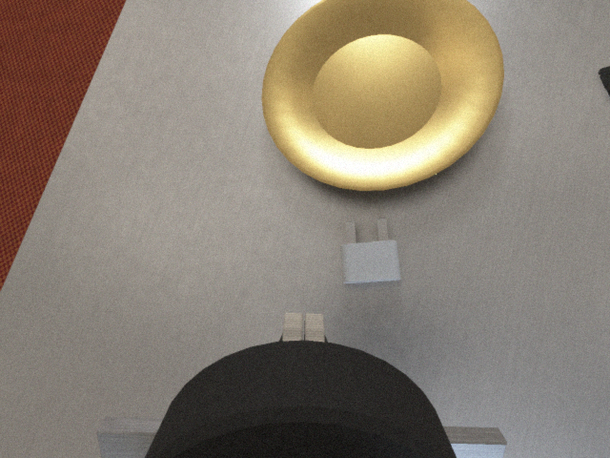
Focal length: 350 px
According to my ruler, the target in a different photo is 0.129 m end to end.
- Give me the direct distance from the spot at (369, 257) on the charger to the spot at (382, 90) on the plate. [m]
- 0.133 m
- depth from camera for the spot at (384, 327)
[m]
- 0.238 m
